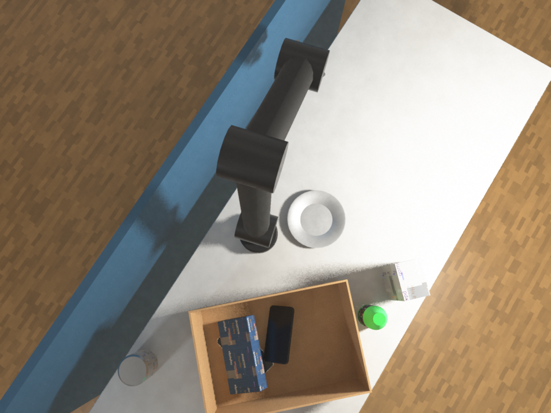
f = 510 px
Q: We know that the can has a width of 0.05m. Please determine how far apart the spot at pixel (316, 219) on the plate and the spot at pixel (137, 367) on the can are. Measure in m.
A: 0.42m
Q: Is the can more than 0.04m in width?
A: yep
